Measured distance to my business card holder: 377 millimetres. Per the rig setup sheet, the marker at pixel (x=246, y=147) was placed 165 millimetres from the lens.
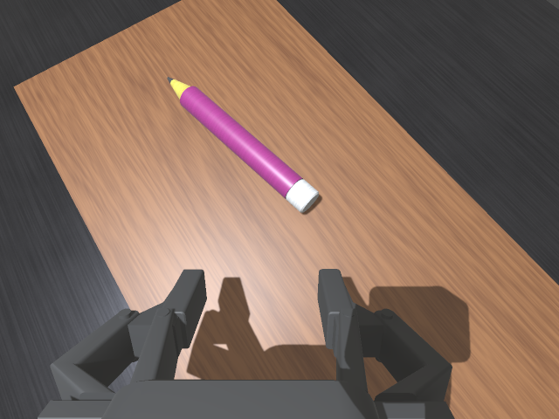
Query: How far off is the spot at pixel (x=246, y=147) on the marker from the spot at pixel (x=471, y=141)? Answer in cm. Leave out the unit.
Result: 13.2
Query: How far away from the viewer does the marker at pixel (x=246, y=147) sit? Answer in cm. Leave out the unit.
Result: 16.5
